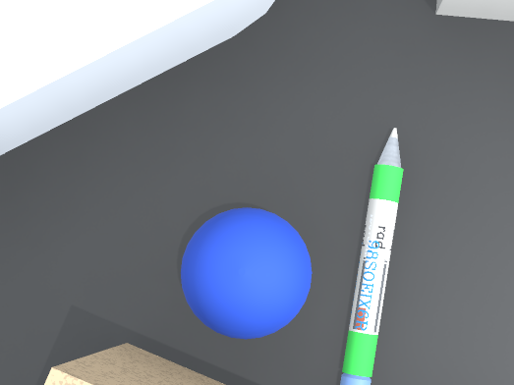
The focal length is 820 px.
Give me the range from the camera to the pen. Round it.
25 centimetres
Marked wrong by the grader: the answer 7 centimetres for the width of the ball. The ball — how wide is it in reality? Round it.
4 centimetres
